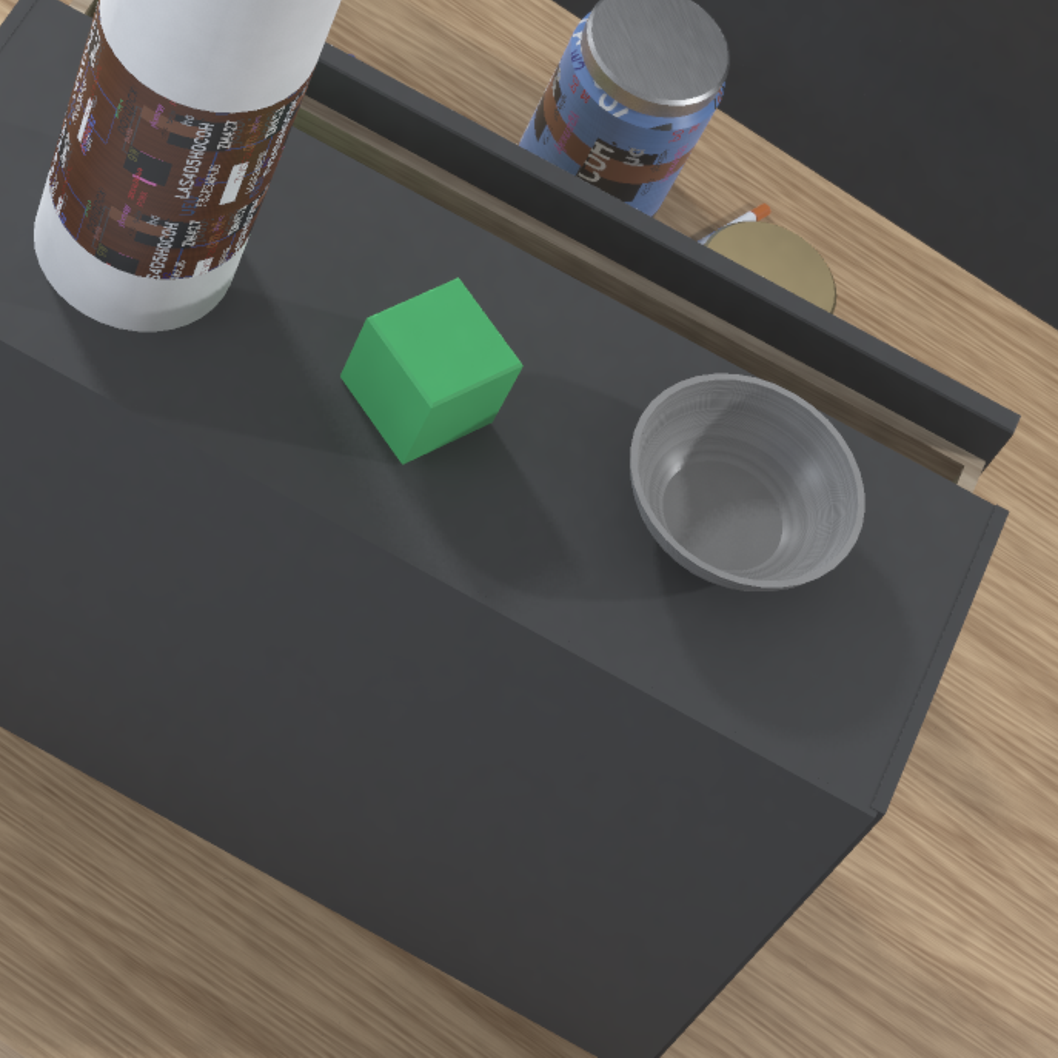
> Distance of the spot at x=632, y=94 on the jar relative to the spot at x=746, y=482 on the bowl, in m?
0.4 metres
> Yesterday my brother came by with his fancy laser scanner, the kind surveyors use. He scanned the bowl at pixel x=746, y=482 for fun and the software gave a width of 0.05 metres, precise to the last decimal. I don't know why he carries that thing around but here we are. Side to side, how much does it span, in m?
0.05 metres
